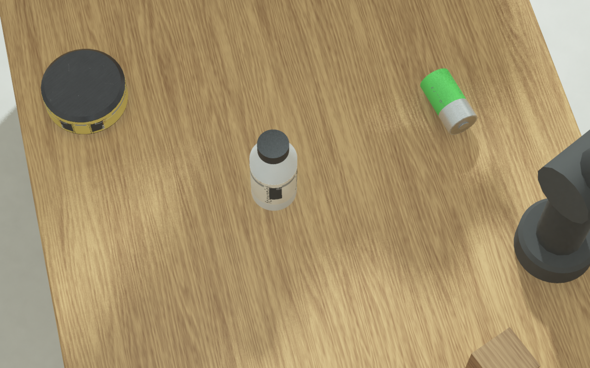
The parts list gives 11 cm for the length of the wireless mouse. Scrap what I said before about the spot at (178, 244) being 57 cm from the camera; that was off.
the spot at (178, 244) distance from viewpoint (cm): 128
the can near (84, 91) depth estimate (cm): 131
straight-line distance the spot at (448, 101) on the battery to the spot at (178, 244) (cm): 31
